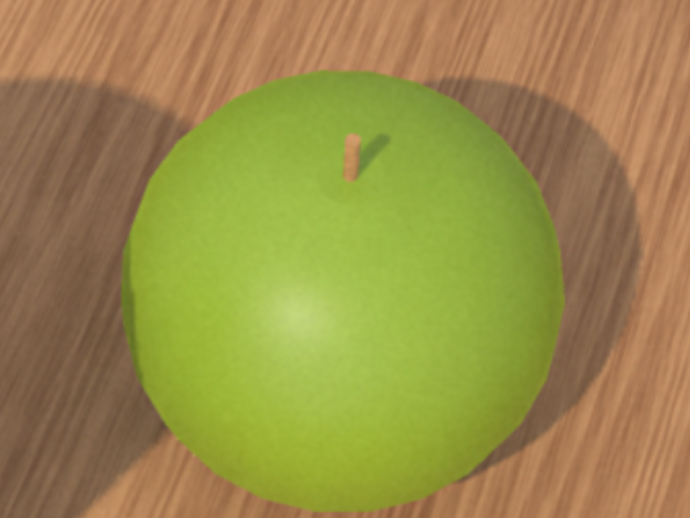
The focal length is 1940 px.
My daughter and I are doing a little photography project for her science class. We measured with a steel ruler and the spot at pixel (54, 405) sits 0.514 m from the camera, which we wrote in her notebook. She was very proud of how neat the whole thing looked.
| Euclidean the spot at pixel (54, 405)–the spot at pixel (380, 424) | 0.117 m |
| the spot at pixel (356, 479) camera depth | 0.445 m |
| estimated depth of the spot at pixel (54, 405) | 0.514 m |
